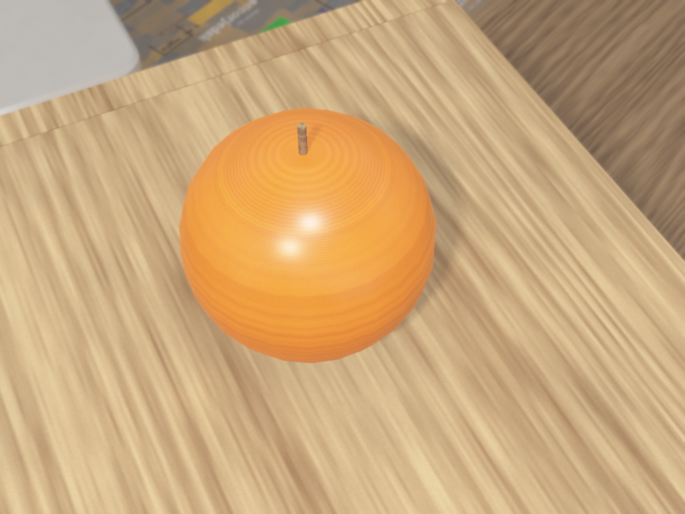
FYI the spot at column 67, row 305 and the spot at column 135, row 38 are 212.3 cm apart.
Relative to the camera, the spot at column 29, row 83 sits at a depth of 154.6 cm.
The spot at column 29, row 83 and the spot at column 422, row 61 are 116.5 cm apart.
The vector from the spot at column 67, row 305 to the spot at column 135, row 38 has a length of 212.3 cm.
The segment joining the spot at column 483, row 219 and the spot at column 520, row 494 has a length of 12.3 cm.
